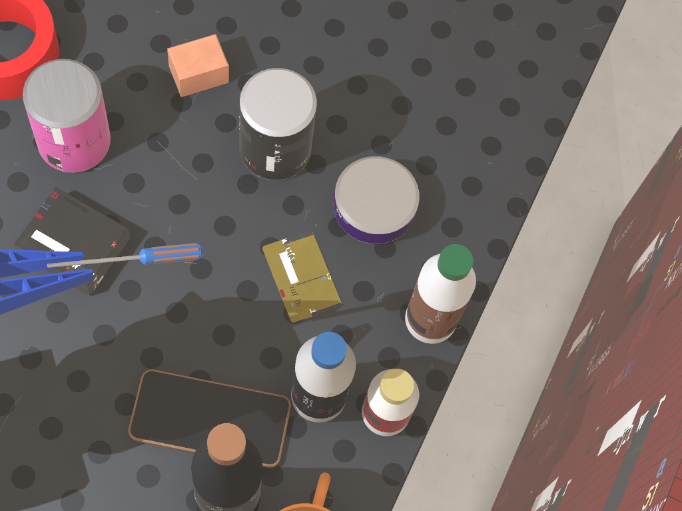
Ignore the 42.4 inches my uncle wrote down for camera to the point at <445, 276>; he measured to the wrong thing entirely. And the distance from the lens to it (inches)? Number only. 47.5
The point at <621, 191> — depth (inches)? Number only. 84.7
